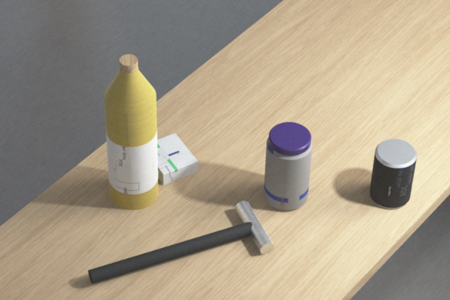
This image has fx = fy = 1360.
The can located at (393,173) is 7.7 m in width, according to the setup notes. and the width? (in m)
I think there's been a mix-up: it looks like 0.07 m, not 7.7 m.
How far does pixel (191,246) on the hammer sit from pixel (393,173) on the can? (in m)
~0.38 m
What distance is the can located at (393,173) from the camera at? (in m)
~2.37 m
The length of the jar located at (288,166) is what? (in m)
~0.16 m
